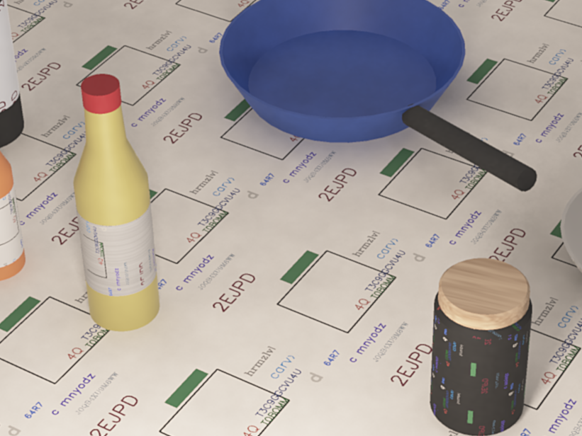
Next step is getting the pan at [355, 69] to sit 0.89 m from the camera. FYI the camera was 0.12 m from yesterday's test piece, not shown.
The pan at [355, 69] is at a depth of 1.75 m.
